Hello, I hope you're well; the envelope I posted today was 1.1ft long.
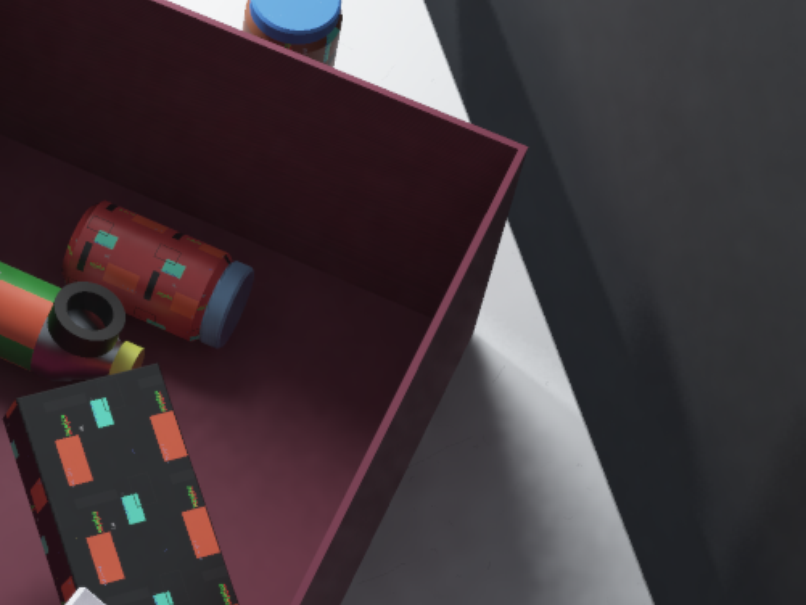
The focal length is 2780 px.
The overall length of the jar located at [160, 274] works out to 0.4ft.
